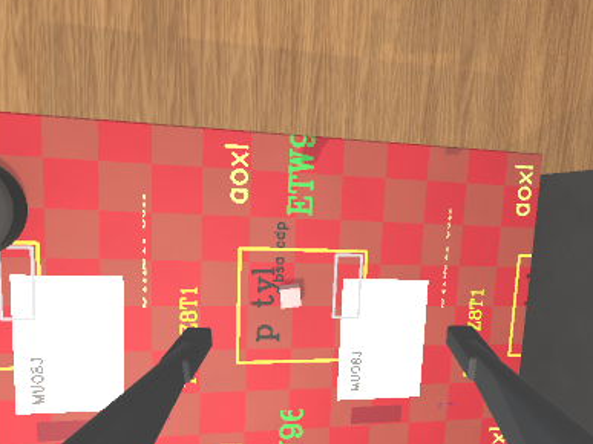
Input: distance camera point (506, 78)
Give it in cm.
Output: It's about 108.6cm away.
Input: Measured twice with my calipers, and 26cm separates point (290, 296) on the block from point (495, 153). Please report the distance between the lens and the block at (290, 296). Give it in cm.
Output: Depth: 31.9cm.
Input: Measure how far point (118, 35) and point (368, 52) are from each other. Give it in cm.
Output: Straight line: 69.7cm.
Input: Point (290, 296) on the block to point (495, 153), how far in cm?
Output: According to the information above, 26cm.
